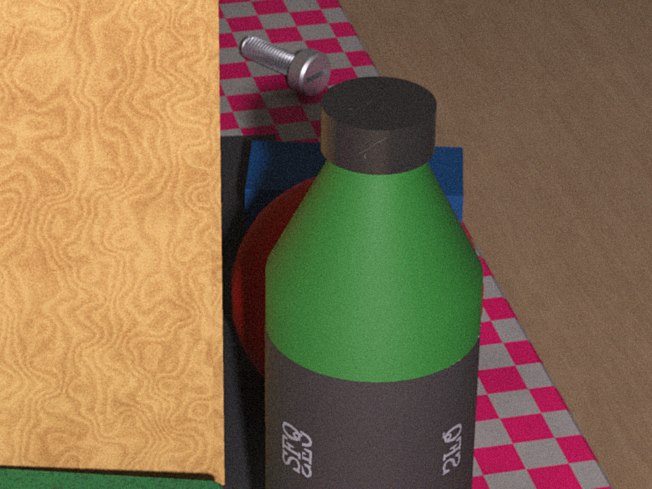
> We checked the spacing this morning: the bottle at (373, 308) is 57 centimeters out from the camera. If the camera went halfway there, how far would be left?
28.5 centimeters
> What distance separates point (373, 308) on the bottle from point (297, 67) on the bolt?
33.6 centimeters
